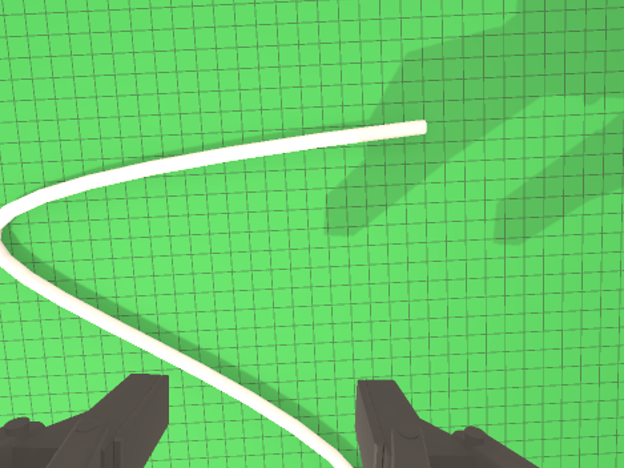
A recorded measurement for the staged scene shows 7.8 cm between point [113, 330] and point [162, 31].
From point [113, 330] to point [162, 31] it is 7.8 cm.
